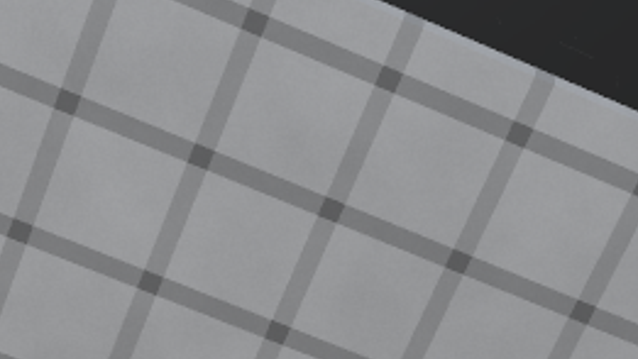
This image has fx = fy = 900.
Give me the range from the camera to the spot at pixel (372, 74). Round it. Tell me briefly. In camera coordinates, the spot at pixel (372, 74) has a depth of 20 cm.
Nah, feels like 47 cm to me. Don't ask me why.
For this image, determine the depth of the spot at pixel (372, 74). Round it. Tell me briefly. The distance between the lens and the spot at pixel (372, 74) is 20 cm.
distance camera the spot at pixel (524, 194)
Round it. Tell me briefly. In camera coordinates, the spot at pixel (524, 194) has a depth of 21 cm.
